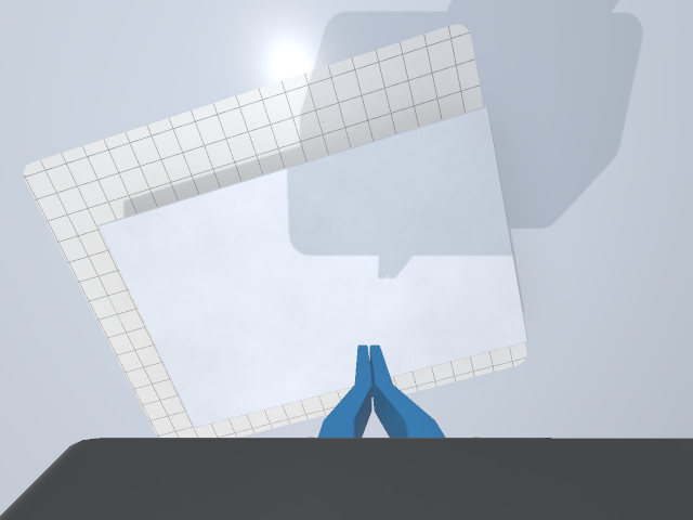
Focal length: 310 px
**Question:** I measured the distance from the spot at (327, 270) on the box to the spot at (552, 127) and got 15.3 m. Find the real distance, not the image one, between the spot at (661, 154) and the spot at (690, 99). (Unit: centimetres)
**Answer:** 3.1 cm

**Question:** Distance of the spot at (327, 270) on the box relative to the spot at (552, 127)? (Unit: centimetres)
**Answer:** I think there's been a mix-up: it looks like 15.3 cm, not 15.3 m.

